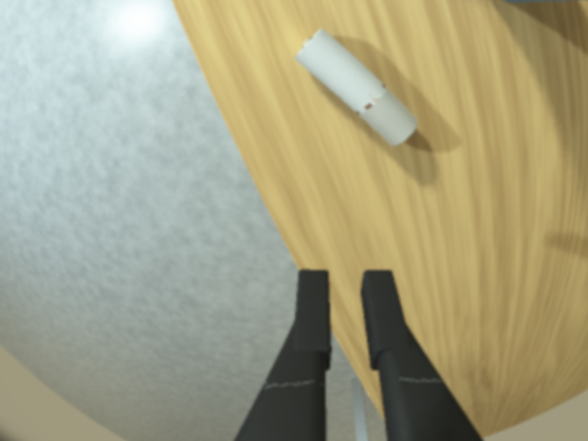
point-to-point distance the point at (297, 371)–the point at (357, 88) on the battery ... 12.5 cm.
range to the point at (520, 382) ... 34.7 cm.
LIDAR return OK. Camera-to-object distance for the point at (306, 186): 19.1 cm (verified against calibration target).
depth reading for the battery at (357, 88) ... 13.8 cm.
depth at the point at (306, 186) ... 19.1 cm.
